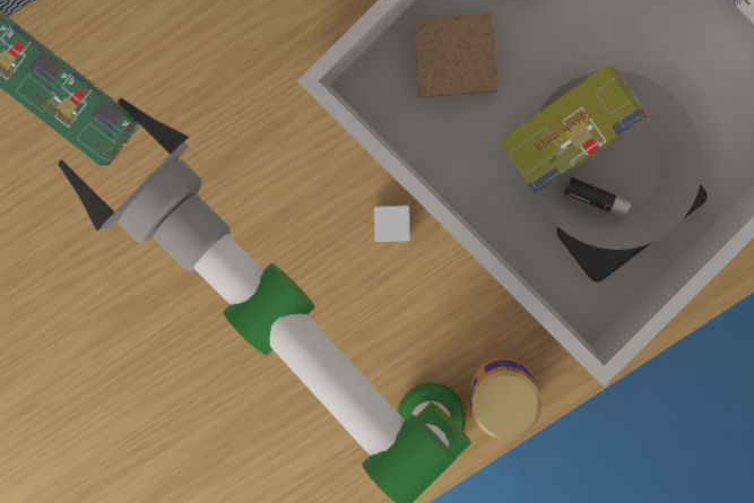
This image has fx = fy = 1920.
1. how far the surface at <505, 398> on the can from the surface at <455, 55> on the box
Around 1 foot
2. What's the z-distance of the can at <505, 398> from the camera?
Around 6 feet
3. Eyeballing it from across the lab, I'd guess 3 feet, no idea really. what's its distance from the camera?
Around 6 feet
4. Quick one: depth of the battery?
Around 6 feet
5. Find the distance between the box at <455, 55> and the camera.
Around 6 feet
